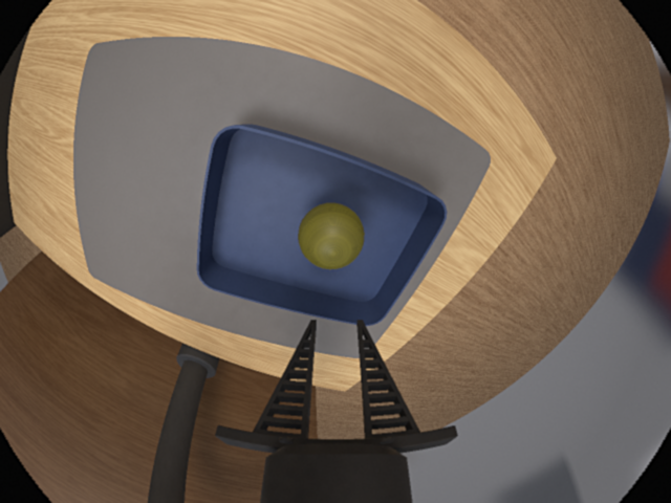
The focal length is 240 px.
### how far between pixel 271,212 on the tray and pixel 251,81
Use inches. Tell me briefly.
About 5.7 inches apart.

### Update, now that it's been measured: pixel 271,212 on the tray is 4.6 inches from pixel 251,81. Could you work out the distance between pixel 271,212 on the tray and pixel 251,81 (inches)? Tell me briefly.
I get 4.6 inches.

